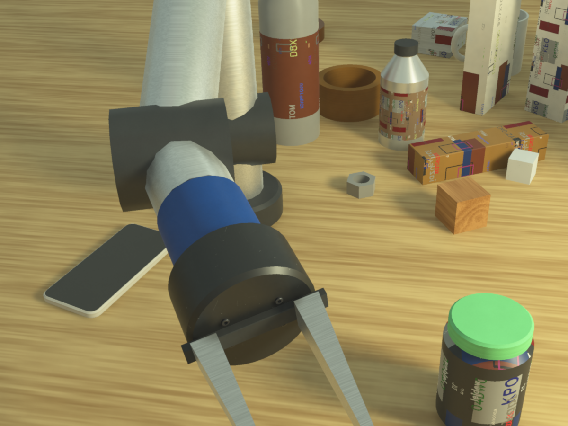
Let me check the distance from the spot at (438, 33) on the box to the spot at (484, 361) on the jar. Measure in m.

0.814 m

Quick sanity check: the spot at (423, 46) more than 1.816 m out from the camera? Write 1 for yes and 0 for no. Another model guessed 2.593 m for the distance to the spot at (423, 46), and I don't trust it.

0

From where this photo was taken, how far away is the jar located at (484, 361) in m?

0.535 m

